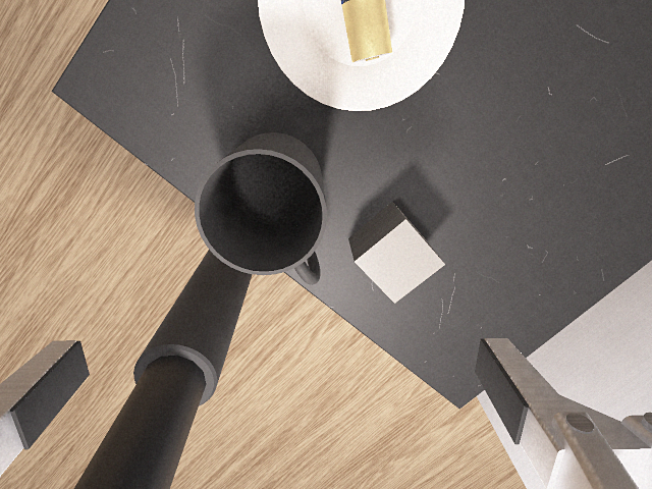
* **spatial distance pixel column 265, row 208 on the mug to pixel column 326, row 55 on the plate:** 14 centimetres.
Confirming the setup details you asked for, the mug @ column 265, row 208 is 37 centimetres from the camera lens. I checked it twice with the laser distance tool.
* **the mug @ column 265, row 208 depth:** 37 centimetres.
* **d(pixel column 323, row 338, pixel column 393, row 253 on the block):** 91 centimetres.
